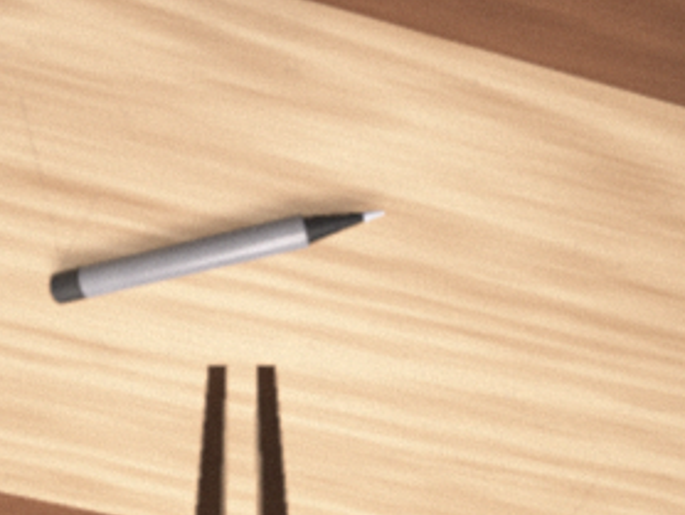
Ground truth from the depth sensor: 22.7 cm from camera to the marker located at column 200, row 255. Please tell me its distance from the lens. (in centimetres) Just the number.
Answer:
22.7
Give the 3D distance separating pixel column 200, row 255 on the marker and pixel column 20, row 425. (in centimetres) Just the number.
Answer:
13.2
